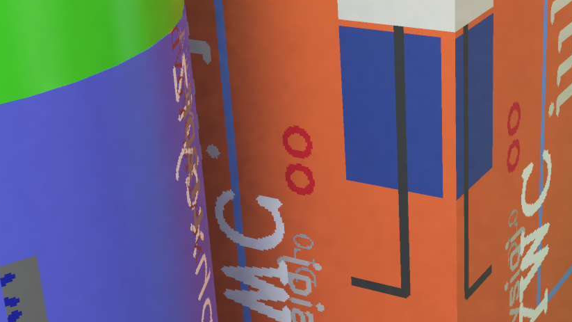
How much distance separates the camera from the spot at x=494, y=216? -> Around 19.6 cm
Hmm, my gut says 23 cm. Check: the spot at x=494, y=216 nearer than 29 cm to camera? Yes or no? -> Yes
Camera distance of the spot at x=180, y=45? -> Around 15.9 cm
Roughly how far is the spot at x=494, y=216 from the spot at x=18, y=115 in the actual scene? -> Around 9 cm
